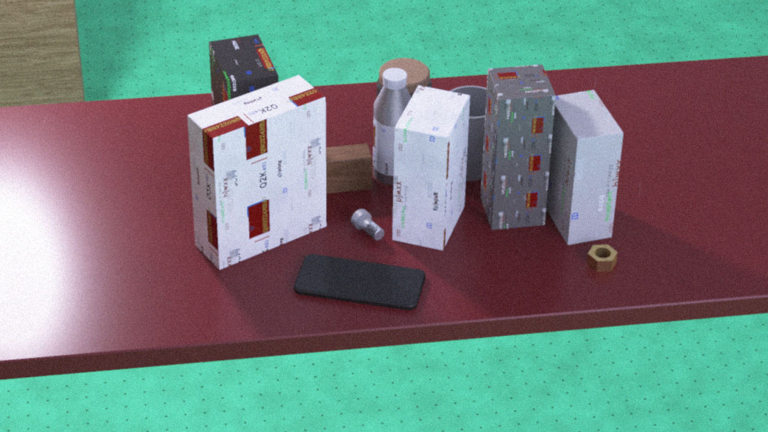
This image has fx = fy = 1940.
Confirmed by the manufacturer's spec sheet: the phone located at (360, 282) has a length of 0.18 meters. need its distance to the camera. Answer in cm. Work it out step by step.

Real size = 18.0 cm (given)
Endpoints: (299, 273), (421, 290)
Size in pixels = √((421 − 299)² + (290 − 273)²) = 123 px
Distance from the camera = focal length × real size / size in pixels = 1940 × 18.0 / 123 = 283.9 cm
